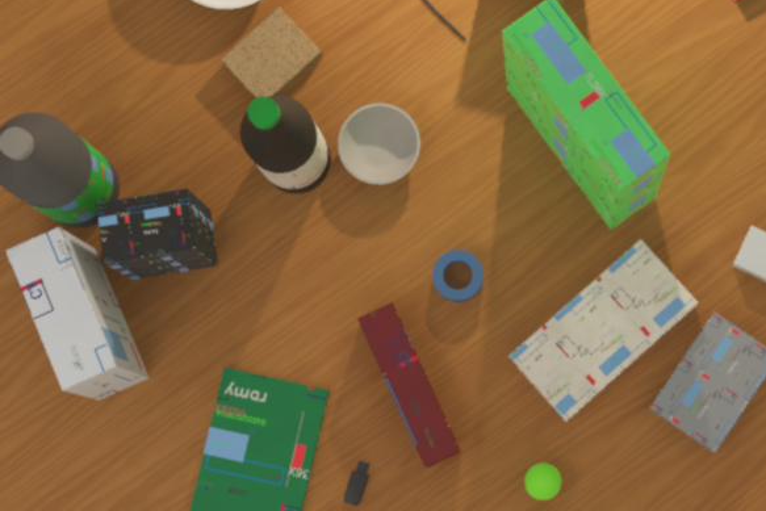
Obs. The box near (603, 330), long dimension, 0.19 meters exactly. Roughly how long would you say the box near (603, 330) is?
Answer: 0.19 meters
